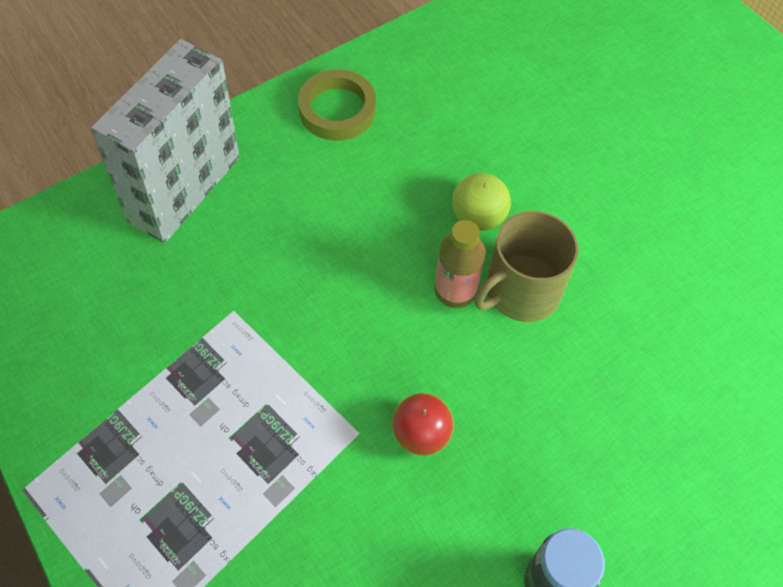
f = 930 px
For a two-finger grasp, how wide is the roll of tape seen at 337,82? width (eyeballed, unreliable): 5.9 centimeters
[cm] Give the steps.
Depth ~ 125.8 cm
Edge pixels: (298, 105), (375, 105)
Apparent span = 375 - 298 = 77 px
Real span = depth * apparent span / focal length = 125.8 * 77 / 930 = 10.4 cm
